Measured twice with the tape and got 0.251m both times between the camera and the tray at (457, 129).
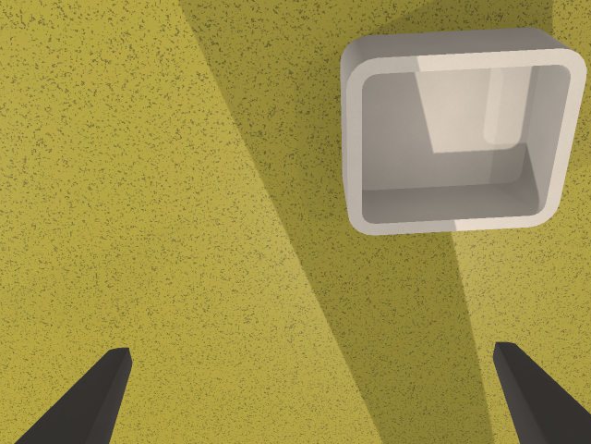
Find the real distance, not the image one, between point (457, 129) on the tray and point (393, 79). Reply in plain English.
I get 0.038m.
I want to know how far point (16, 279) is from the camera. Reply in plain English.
Depth: 0.299m.
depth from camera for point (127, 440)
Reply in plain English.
The depth is 0.367m.
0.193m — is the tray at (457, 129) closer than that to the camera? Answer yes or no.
No
